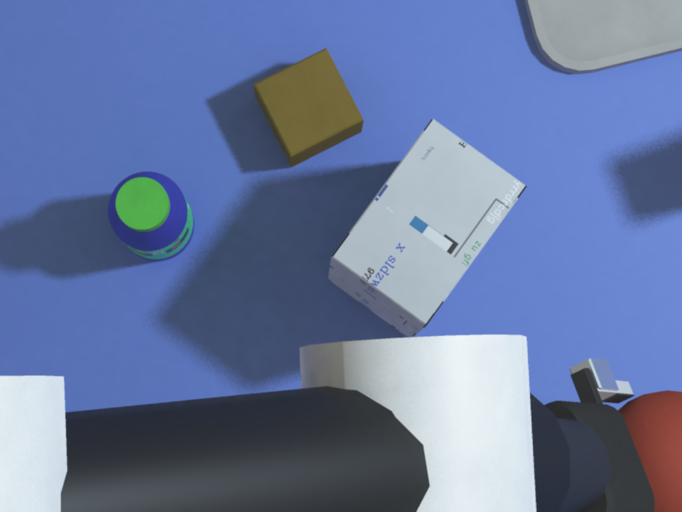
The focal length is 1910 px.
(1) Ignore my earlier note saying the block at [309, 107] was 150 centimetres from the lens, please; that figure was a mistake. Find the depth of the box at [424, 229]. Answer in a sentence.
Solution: Relative to the camera, the box at [424, 229] sits at a depth of 104 centimetres.
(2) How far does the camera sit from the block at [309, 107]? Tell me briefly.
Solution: The depth at the block at [309, 107] is 115.8 centimetres.
